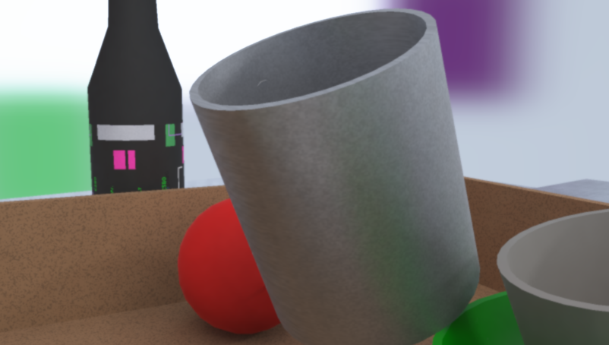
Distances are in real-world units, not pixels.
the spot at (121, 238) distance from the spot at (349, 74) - 188 millimetres.
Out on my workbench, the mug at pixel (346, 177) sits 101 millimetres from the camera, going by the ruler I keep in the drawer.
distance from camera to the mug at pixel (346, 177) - 101 millimetres.
